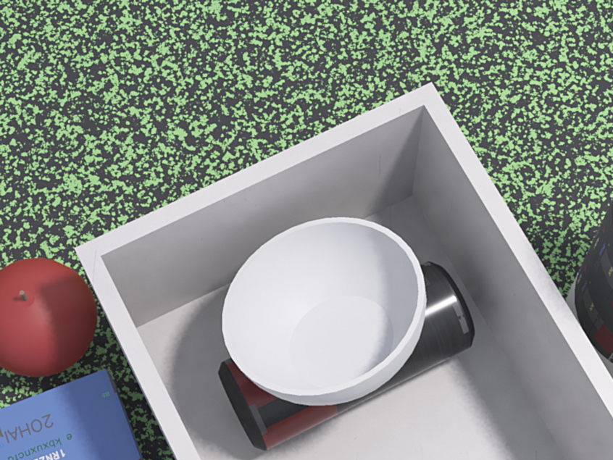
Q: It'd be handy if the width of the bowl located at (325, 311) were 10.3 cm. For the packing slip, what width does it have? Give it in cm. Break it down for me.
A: Depth ≈ 70.2 cm
Opposite edges: (255, 382), (400, 237)
Size in pixels = √((400 − 255)² + (382 − 237)²) = 205 px
Focal length ≈ 1410 px
Real size = depth × size in pixels / focal length = 70.2 × 205 / 1410 = 10.2 cm
